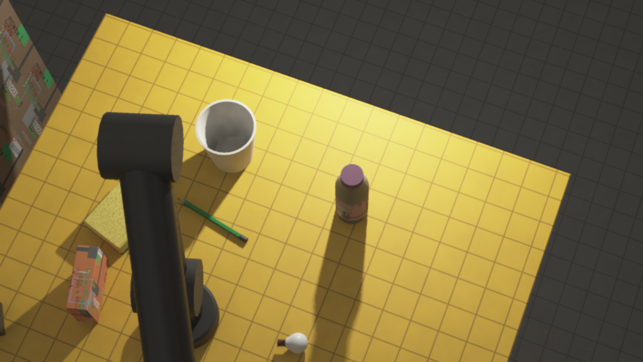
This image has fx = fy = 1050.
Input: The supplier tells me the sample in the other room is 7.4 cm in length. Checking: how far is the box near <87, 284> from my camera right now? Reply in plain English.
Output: In camera coordinates, the box near <87, 284> has a depth of 138 cm.
